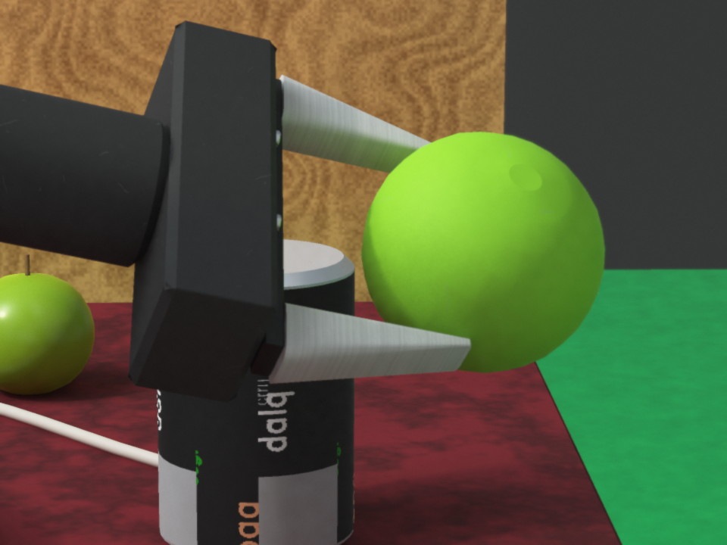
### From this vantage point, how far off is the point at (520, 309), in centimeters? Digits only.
58.5

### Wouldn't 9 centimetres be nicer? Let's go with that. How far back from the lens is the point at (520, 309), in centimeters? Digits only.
58.5

